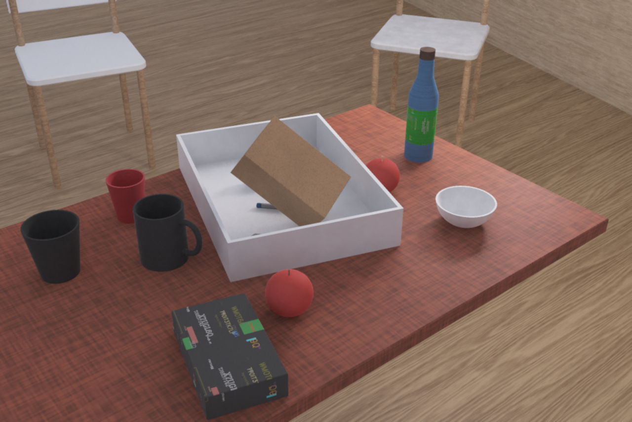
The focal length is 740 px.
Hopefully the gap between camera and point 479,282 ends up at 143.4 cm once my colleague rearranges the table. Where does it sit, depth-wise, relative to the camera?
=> 117.9 cm
